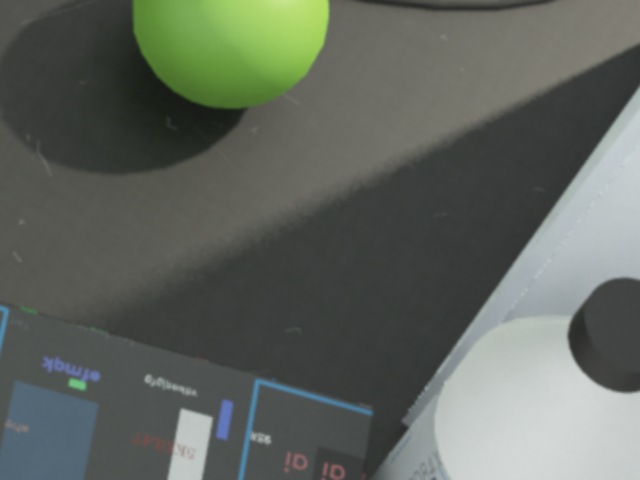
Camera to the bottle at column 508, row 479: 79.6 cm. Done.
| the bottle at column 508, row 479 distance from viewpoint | 79.6 cm. |
